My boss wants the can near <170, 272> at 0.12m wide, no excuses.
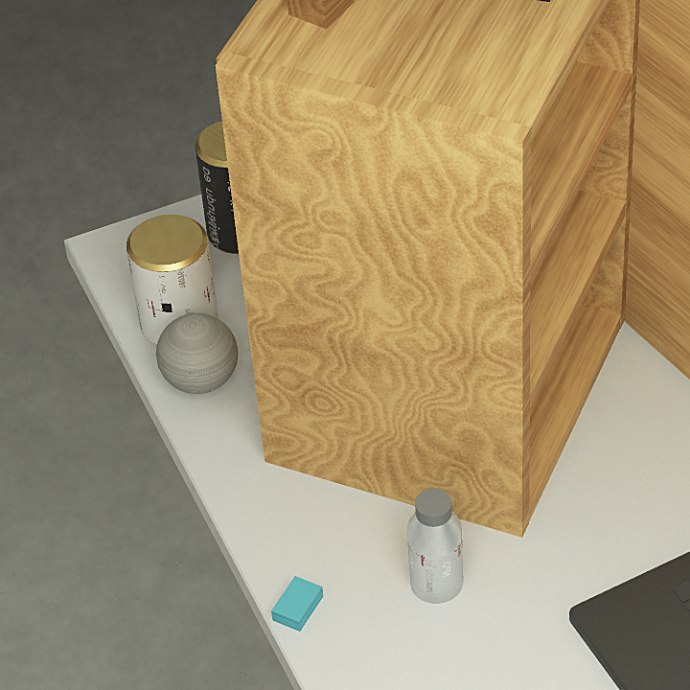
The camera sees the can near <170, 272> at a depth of 2.08m.
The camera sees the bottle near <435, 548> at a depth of 1.89m.
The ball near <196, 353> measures 0.07m across.
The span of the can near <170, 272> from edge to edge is 0.07m.
